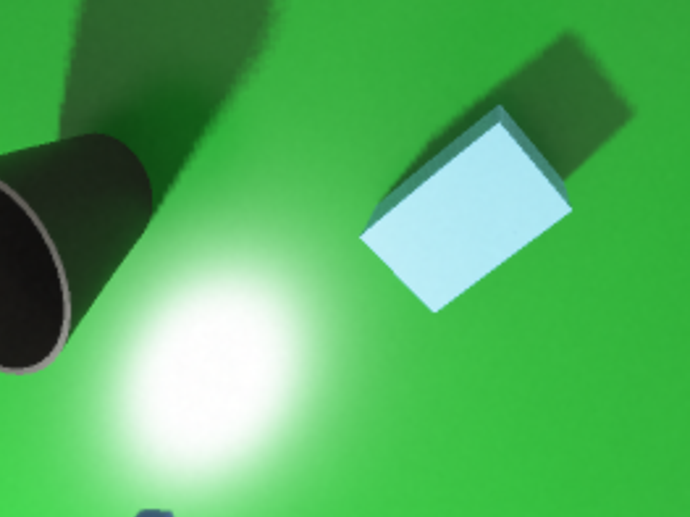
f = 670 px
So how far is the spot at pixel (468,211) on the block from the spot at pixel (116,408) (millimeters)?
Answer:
Roughly 254 millimeters
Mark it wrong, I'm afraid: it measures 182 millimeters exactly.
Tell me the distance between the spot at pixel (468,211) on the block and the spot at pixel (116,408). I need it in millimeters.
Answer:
182 millimeters
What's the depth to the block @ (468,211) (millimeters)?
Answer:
Roughly 183 millimeters
